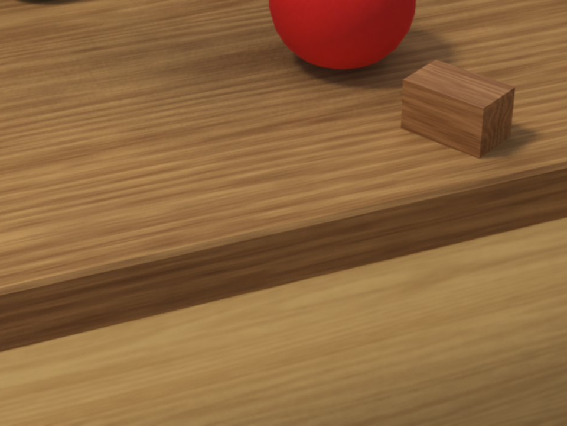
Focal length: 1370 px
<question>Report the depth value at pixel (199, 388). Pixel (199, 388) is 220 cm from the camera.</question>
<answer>220 cm</answer>
